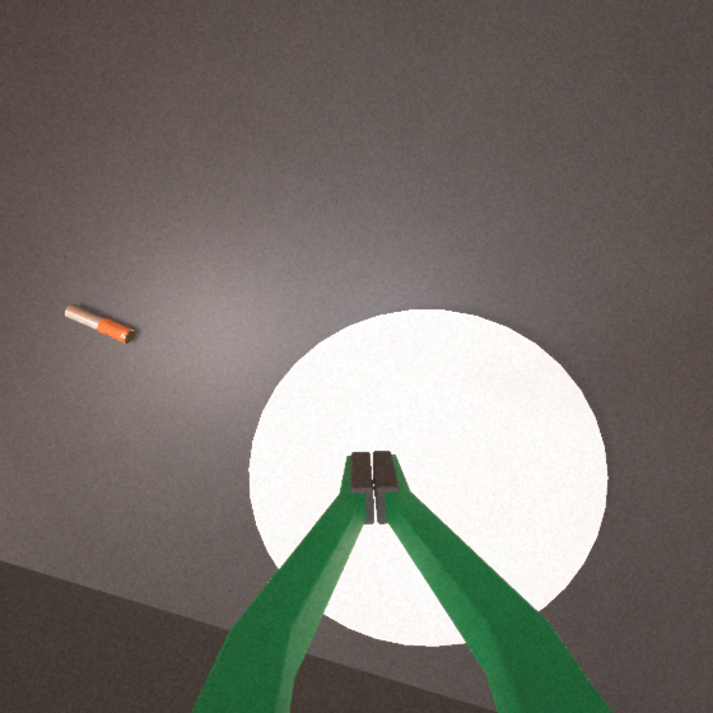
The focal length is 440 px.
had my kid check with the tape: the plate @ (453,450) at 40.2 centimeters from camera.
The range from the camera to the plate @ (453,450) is 40.2 centimeters.
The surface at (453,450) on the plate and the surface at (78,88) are 45.9 centimeters apart.
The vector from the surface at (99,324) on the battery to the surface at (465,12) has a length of 40.6 centimeters.
